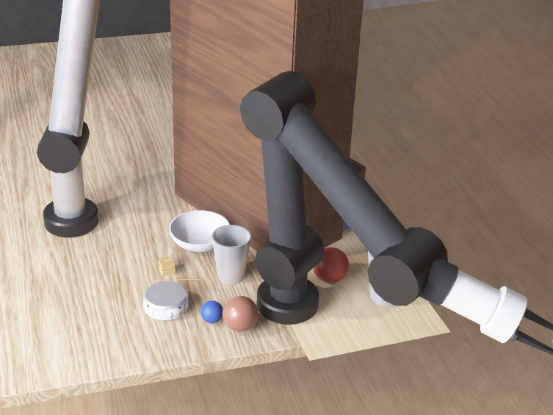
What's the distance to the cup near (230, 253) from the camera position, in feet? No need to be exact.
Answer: About 6 ft from the camera.
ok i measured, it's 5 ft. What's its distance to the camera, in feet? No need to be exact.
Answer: It's 5 ft.
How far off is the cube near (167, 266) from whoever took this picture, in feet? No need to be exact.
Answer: It's 5 ft away.
